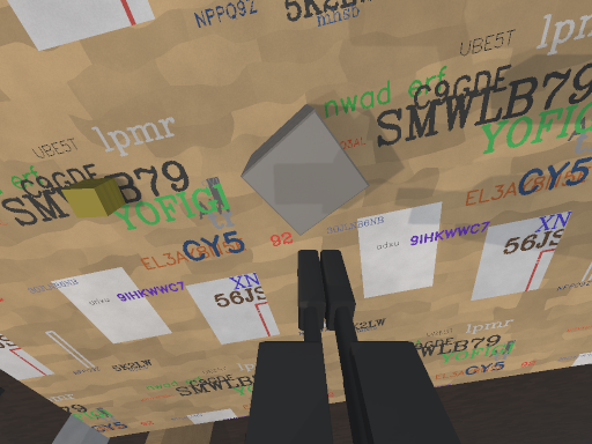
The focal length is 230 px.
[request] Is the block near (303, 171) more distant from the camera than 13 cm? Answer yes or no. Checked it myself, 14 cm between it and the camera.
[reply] Yes
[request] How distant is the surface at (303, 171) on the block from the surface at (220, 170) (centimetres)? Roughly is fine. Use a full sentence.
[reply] The direct distance between the surface at (303, 171) on the block and the surface at (220, 170) works out to 9 cm.
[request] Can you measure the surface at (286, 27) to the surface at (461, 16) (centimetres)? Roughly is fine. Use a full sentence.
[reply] The 3D distance between the surface at (286, 27) and the surface at (461, 16) comes to 12 cm.
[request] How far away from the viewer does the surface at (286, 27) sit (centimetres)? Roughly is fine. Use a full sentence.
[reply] The distance from the camera to the surface at (286, 27) is 15 cm.
